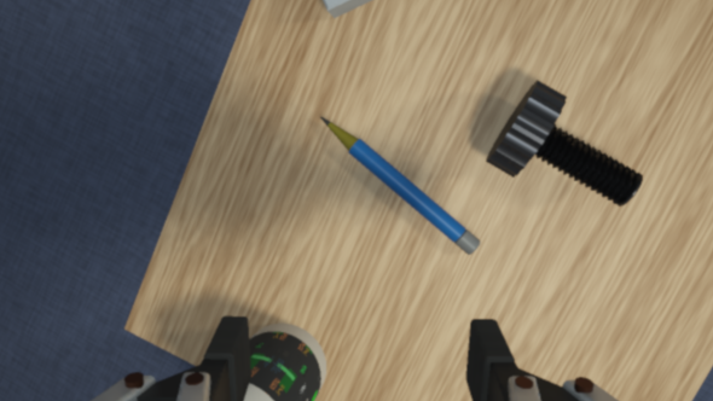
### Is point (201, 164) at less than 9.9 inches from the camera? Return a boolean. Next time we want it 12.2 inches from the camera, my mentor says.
false

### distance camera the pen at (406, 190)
12.1 inches

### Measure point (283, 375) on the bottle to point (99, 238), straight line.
6.4 inches

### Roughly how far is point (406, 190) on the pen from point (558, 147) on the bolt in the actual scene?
3.3 inches

